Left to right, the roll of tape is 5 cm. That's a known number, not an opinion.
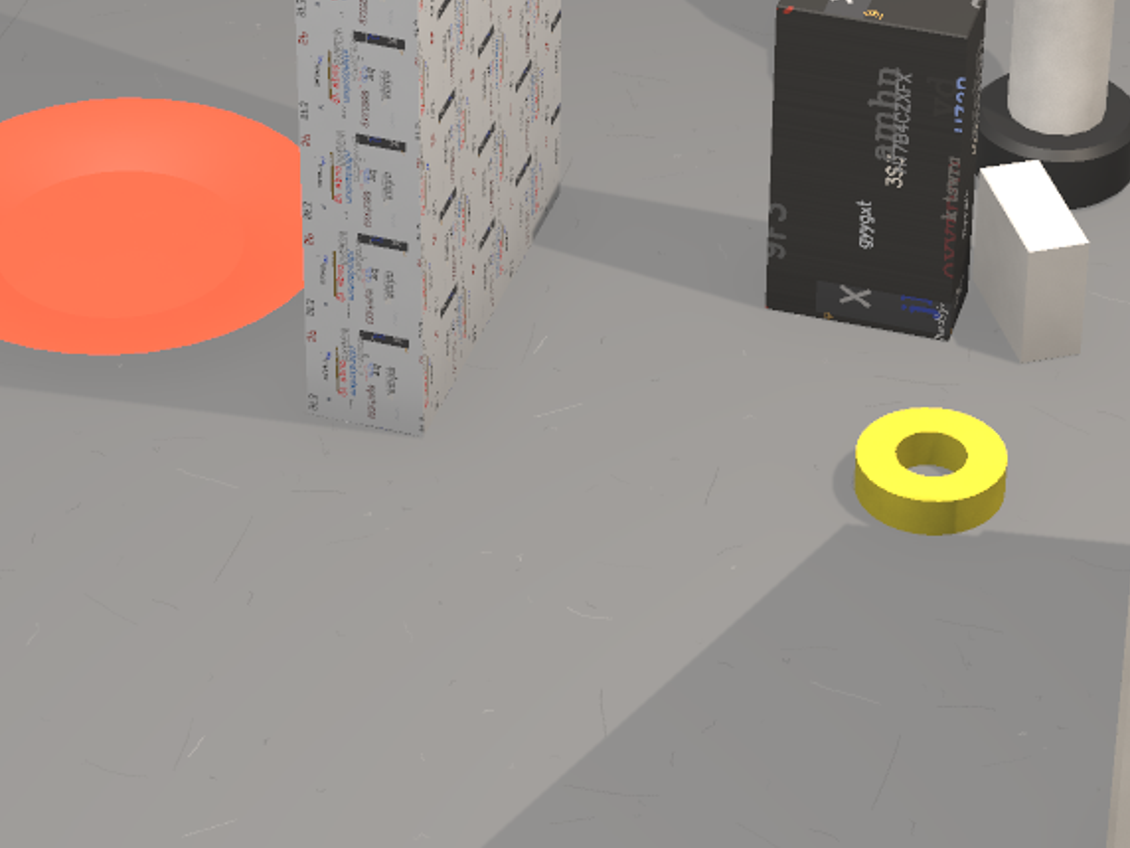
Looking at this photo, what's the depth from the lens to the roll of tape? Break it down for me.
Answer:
Actual span ≈ 5.0 cm (as stated)
Edges: (857, 467), (1005, 475)
Apparent span = √((1005 − 857)² + (475 − 467)²) = 148 px
Focal length ≈ 4900 px
Depth = focal length × actual span ÷ apparent span = 4900 × 5.0 ÷ 148 = 165.5 cm
